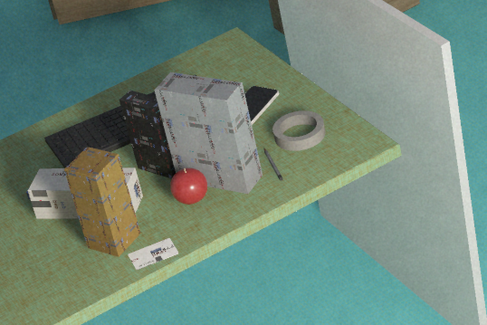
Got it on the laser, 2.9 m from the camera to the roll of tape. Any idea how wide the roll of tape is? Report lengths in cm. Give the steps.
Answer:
Distance: about 290.0 cm (given)
Edges: (274, 135), (323, 125)
Apparent size = sqrt((323 - 274)^2 + (135 - 125)^2) = 50 px
Focal length: about 1620 px
True size = distance * apparent size / focal length = 290.0 * 50 / 1620 = 9.0 cm
